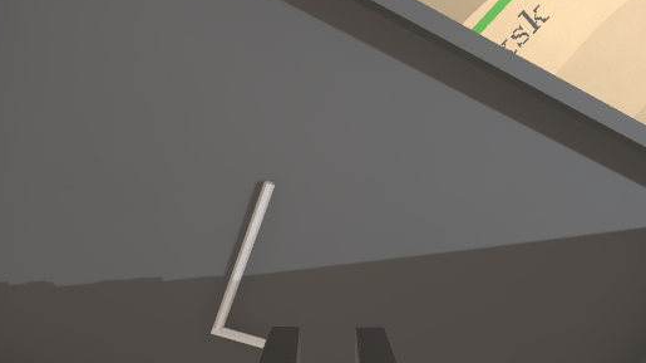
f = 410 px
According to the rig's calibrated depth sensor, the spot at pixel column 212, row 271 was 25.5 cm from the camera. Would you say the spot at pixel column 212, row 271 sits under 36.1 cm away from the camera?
Yes.

